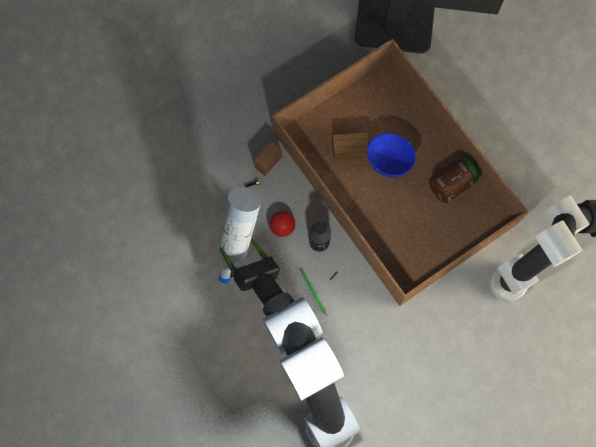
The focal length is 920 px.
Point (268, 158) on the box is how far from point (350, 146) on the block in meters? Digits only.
0.23
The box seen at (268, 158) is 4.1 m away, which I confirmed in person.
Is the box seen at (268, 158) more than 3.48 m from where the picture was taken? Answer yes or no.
yes
